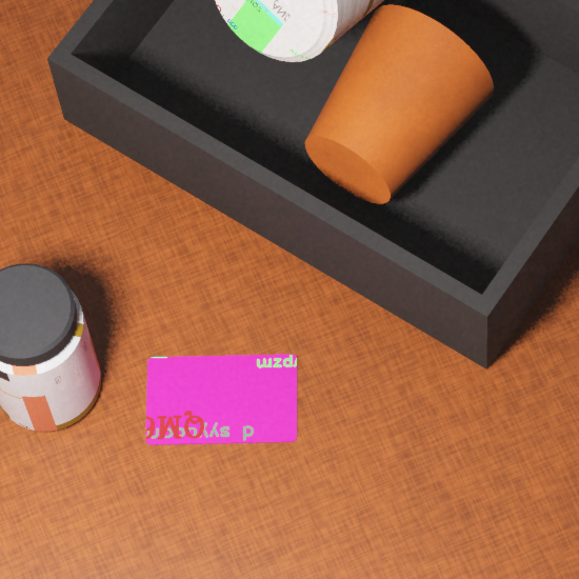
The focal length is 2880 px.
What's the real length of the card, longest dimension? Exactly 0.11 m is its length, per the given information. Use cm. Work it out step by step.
True span ≈ 11.0 cm (as stated)
So the length is 11.0 cm.
